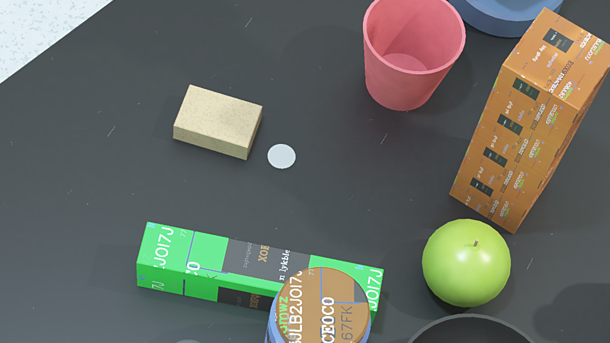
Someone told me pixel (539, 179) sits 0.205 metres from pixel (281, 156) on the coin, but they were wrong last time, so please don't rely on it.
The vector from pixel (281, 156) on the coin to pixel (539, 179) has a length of 0.236 metres.
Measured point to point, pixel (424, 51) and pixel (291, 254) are 0.26 metres apart.
